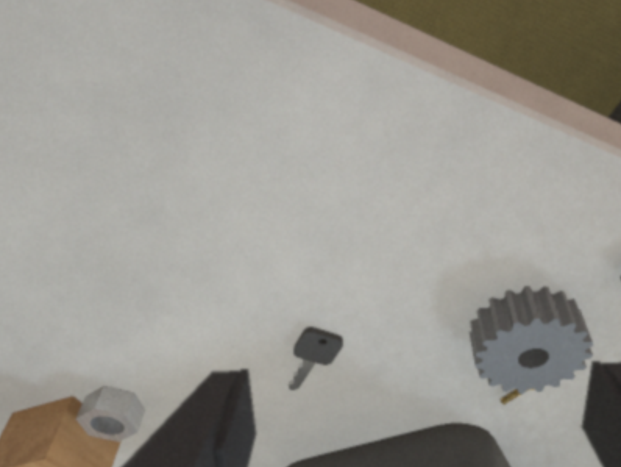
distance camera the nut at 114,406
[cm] approx. 28.9cm
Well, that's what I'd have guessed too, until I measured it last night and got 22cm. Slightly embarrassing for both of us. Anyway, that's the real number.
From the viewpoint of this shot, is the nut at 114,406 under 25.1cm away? yes
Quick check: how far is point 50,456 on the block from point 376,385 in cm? approx. 11.8cm
